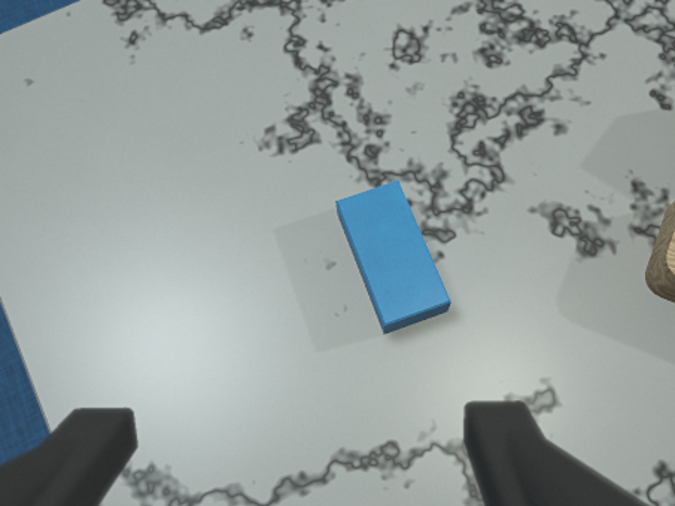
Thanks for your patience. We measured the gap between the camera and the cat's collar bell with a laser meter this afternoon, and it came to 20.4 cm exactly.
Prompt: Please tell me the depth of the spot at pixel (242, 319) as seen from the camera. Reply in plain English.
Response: About 34.7 cm from the camera.

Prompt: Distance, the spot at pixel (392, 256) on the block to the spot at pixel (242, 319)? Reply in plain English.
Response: Roughly 9.1 cm in a straight line.

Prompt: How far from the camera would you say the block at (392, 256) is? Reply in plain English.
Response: That's 33.6 cm.

